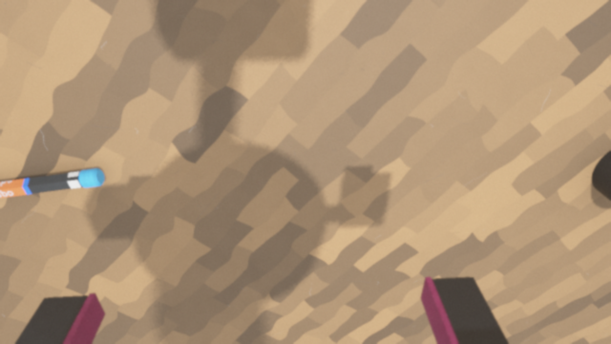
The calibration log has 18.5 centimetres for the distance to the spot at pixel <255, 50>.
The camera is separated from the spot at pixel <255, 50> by 18.5 centimetres.
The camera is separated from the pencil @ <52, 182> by 20.7 centimetres.
